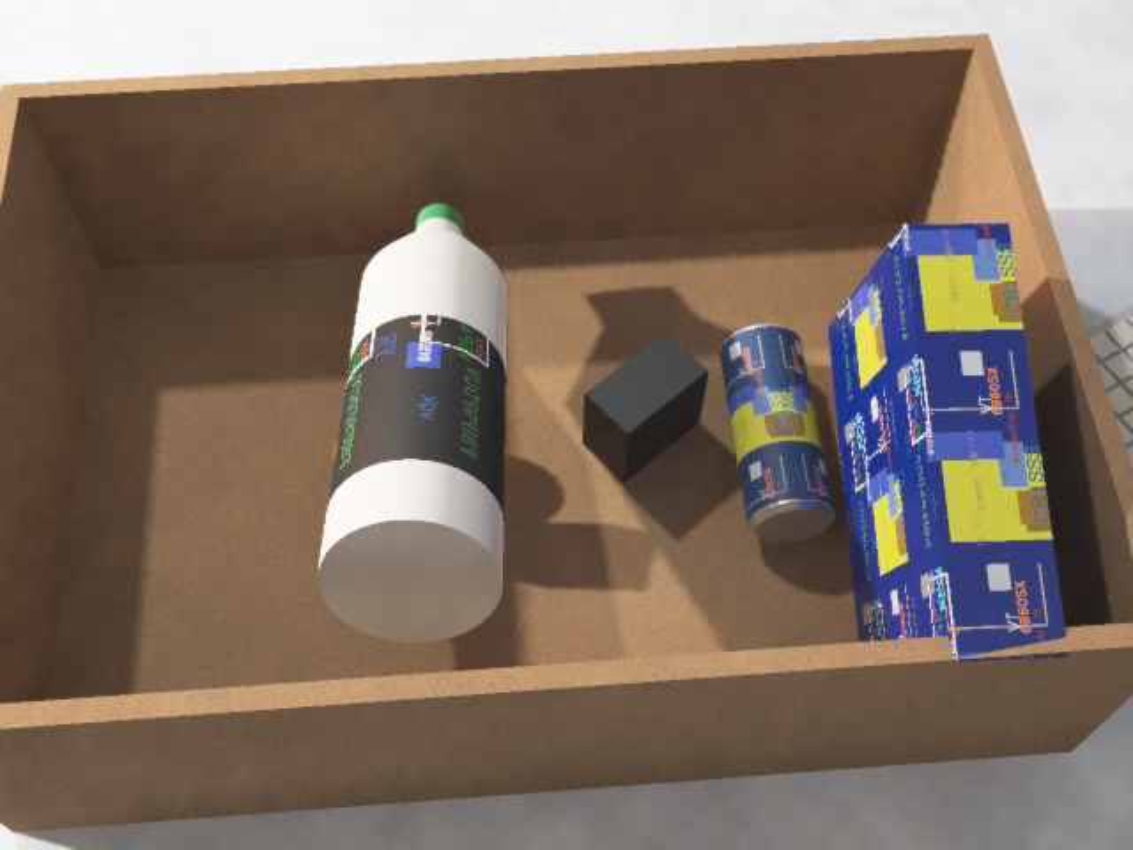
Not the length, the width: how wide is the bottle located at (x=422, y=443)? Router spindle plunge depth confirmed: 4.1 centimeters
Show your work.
Depth: about 70.1 cm
Edge pixels: (341, 421), (503, 425)
Apparent span = sqrt((503 - 341)^2 + (425 - 421)^2) = 162 px
Focal length: about 1360 px
True span = depth * apparent span / focal length = 70.1 * 162 / 1360 = 8.4 cm
